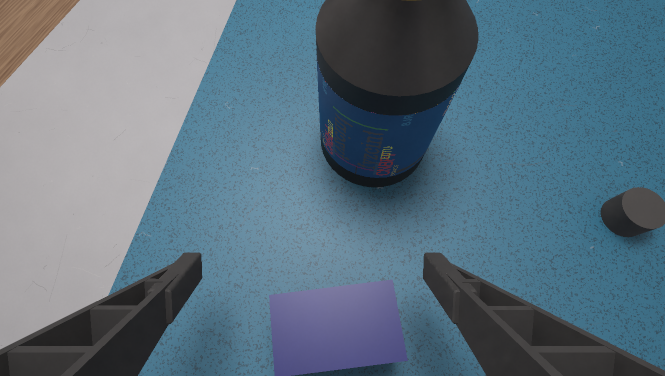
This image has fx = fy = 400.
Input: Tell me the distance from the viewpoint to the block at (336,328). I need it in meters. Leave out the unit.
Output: 0.169
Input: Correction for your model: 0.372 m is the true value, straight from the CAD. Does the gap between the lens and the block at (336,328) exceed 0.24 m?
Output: Yes
